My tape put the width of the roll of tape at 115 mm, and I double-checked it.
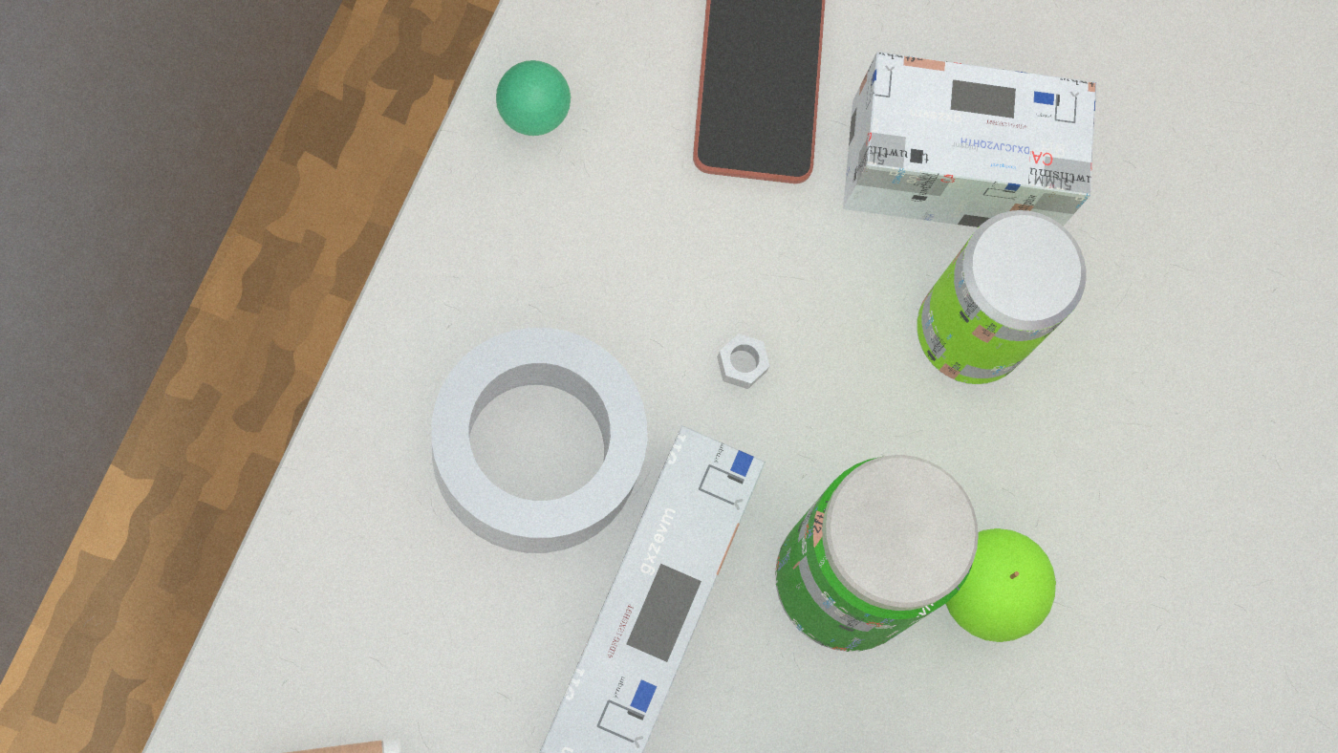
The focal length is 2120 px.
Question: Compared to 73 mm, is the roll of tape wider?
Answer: yep

